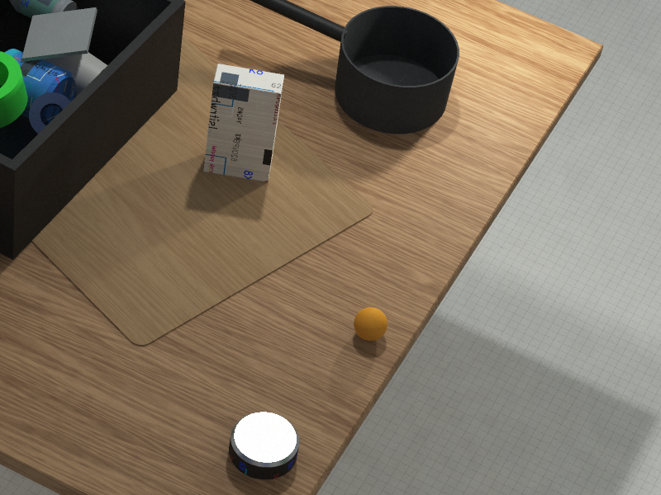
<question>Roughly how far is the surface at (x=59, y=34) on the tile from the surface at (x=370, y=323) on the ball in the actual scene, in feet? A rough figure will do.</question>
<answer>Roughly 2 feet</answer>
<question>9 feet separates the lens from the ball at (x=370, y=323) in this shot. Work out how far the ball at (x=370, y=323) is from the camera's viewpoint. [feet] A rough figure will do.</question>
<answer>9 feet</answer>
